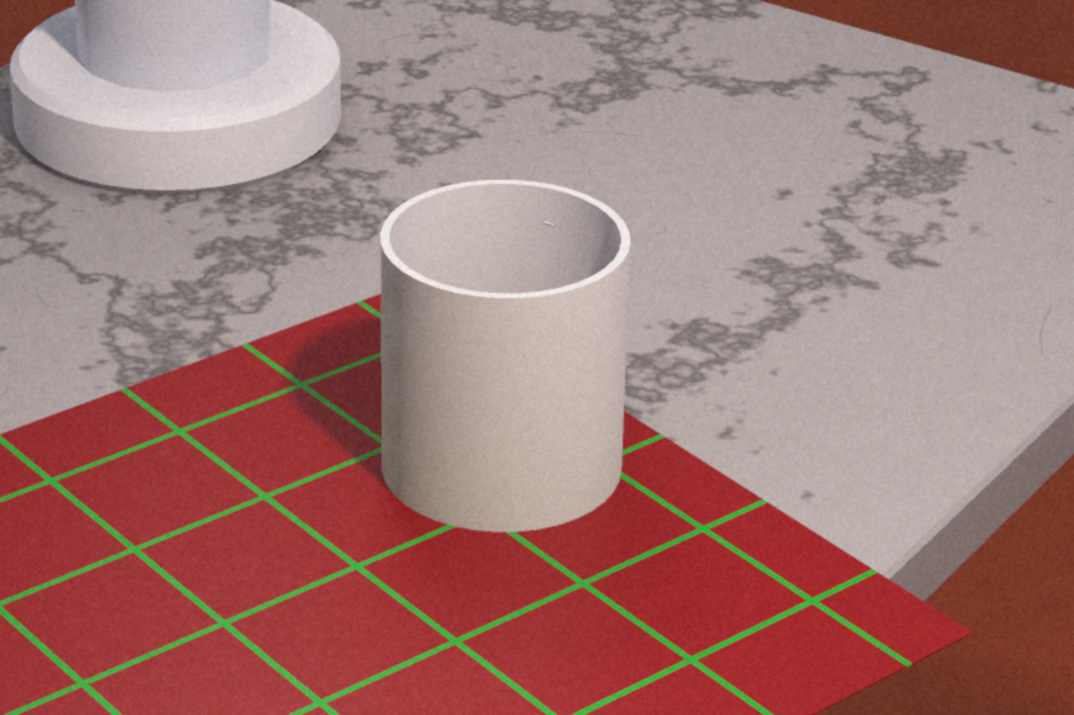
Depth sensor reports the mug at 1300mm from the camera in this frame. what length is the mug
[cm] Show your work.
Depth = 130.0 cm (as stated)
Opposite edges: (505, 180), (505, 530)
Apparent size = 530 - 180 = 350 px
Focal length: about 3050 px
Actual size = depth * apparent size / focal length = 130.0 * 350 / 3050 = 14.9 cm
